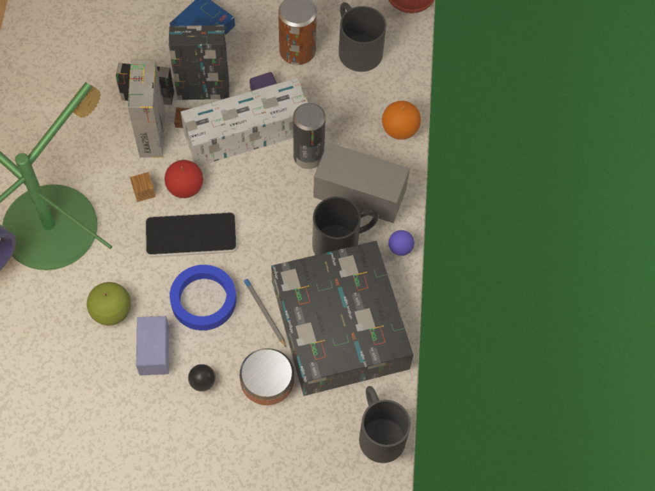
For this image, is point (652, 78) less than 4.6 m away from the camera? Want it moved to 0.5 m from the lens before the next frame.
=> Yes.
